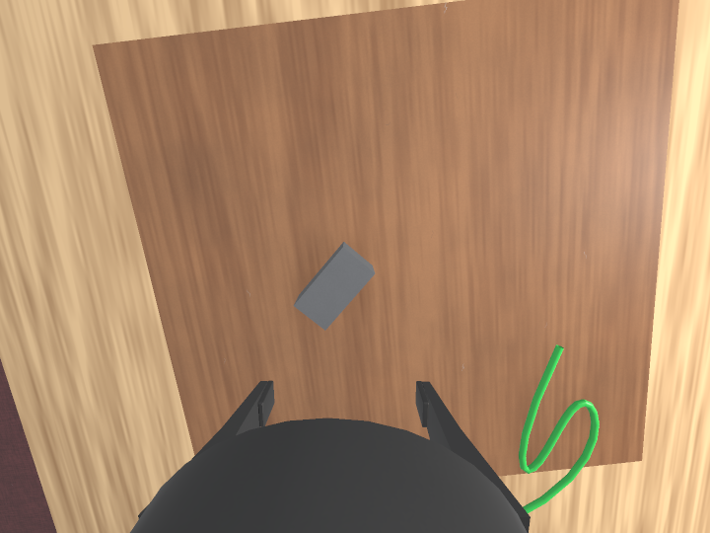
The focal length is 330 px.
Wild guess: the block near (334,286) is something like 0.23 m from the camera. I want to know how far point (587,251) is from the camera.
0.197 m.

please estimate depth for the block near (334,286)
0.177 m.

